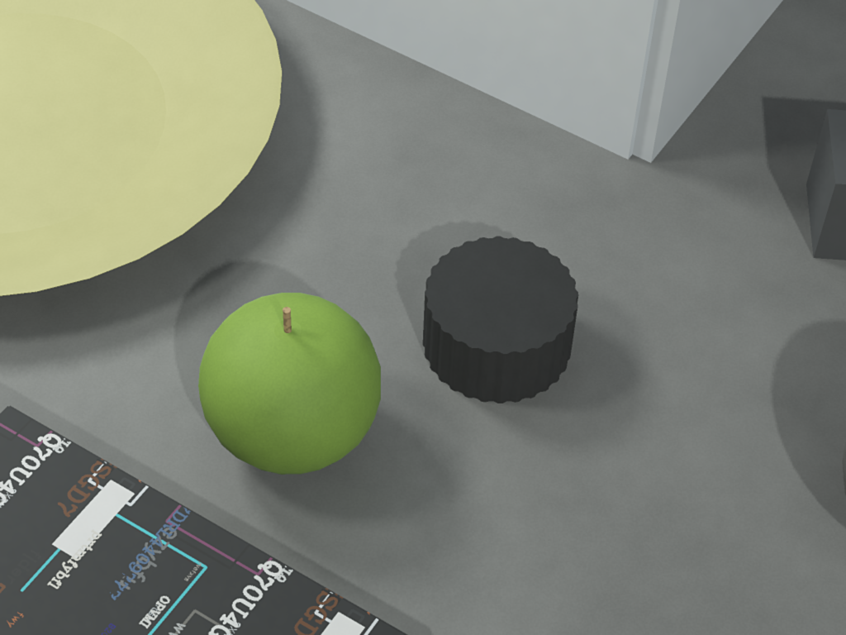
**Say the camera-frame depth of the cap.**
Around 0.601 metres

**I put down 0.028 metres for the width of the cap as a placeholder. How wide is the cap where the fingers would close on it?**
Around 0.052 metres

